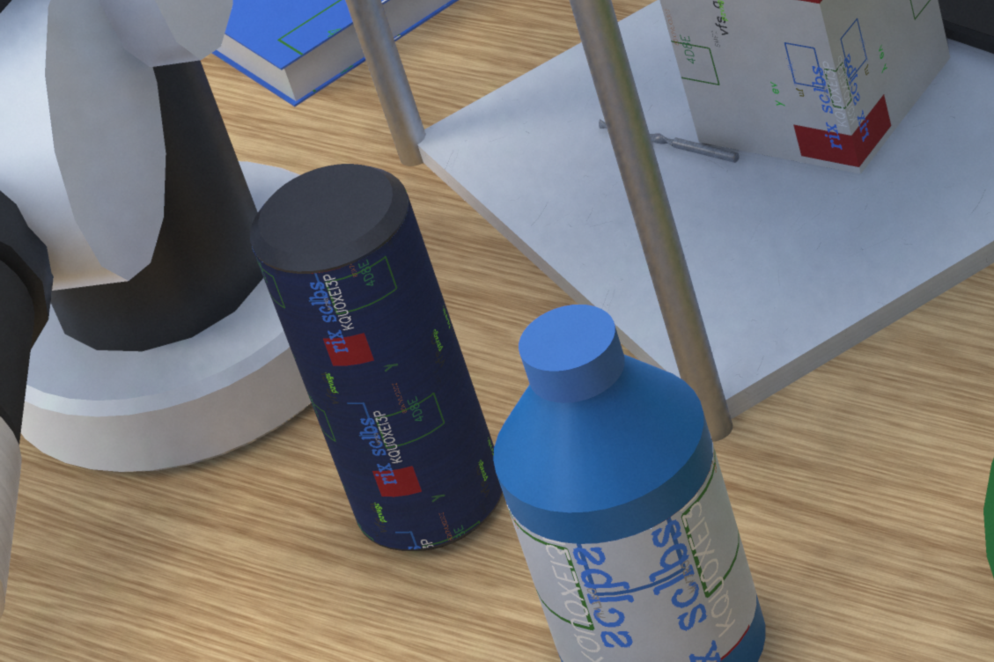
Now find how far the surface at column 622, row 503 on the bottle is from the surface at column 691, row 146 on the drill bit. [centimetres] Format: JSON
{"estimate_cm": 29}
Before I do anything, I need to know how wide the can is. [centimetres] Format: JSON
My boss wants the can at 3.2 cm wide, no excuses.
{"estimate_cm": 5.2}
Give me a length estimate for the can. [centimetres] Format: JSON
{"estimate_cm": 13.9}
